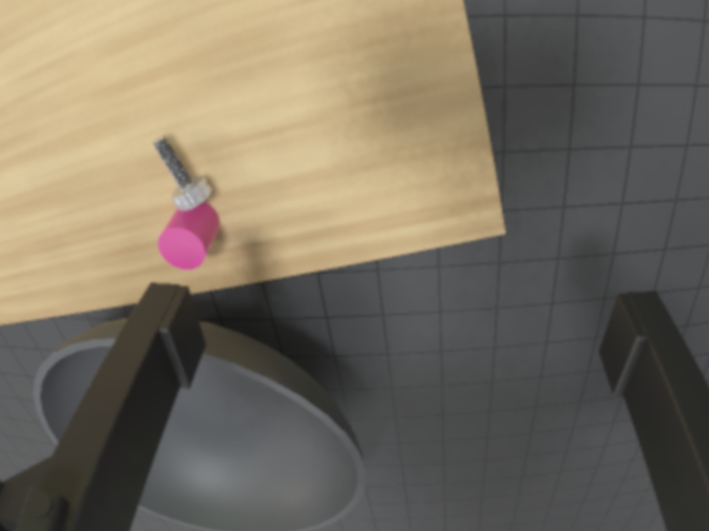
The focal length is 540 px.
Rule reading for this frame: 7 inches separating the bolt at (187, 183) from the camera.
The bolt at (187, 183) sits 7 inches from the camera.
